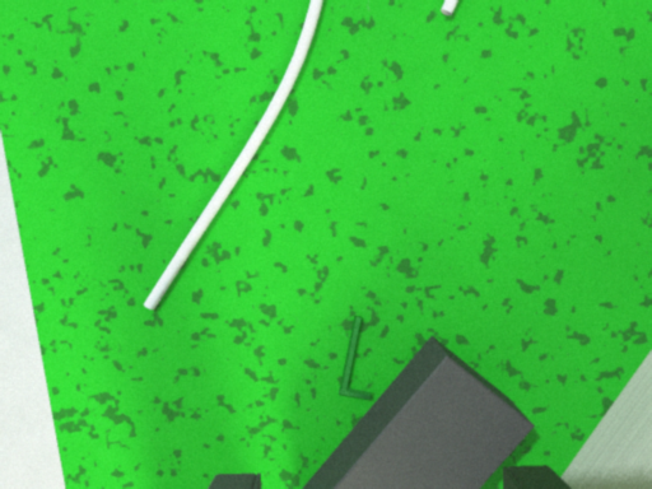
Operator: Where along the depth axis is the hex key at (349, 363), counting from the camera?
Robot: 261 millimetres or so.
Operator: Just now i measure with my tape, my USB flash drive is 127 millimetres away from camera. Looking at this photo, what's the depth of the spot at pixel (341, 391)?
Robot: It's about 263 millimetres away.
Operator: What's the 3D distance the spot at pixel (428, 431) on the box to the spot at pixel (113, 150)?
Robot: About 201 millimetres apart.
